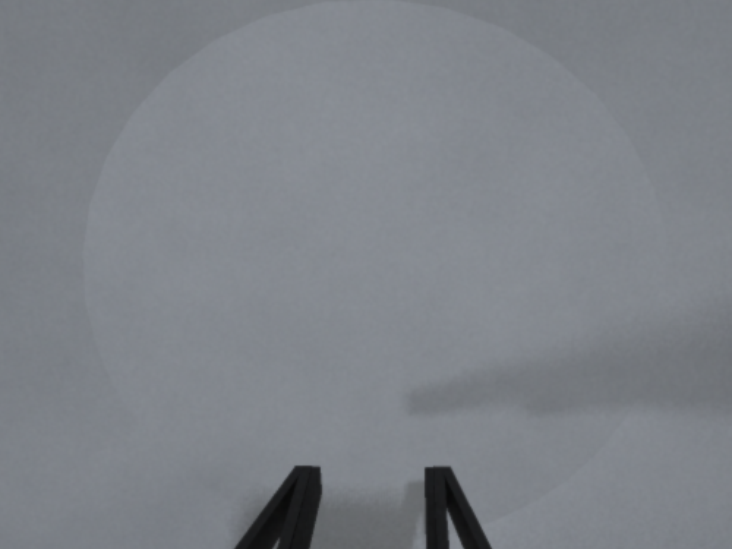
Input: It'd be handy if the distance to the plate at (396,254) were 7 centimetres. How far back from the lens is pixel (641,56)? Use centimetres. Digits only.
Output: 11.8
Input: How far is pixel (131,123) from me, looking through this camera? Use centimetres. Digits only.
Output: 13.5
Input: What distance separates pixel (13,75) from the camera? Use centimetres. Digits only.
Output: 12.6
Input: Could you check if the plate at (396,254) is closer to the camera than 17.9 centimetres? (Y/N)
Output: Y
